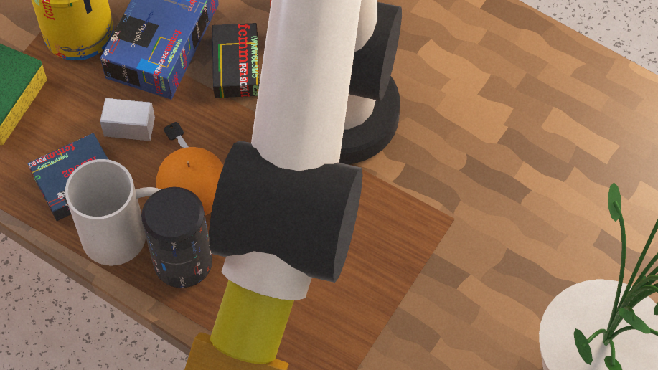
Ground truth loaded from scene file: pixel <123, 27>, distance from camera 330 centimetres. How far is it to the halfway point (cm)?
It works out to 165 centimetres.
